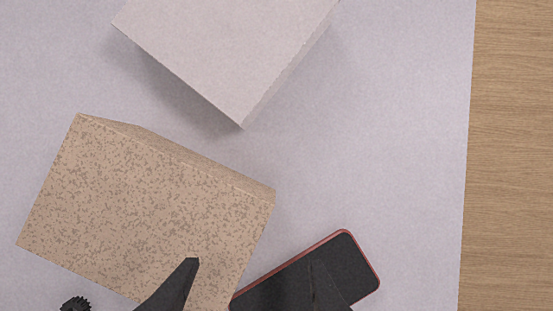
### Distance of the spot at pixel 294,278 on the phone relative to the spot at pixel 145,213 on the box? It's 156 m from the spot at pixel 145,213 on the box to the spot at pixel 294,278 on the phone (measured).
That 156 m doesn't fit this picture. I'd estimate 156 millimetres.

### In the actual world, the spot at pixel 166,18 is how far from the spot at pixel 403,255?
315 millimetres

